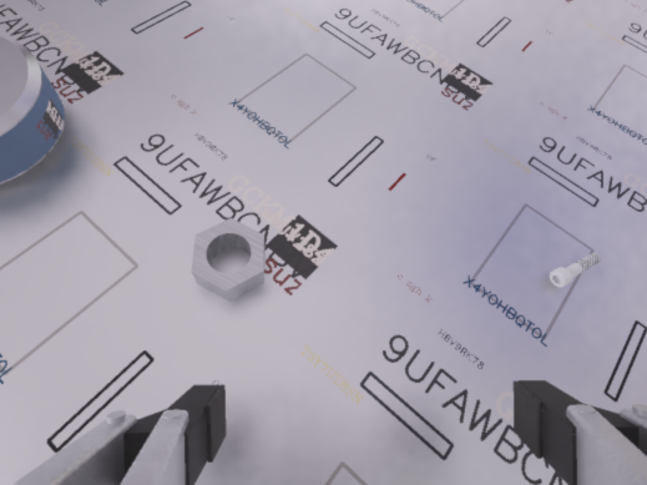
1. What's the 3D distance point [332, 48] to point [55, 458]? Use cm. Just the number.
27.5
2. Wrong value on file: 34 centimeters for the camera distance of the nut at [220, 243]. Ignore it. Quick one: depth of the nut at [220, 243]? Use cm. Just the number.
20.3
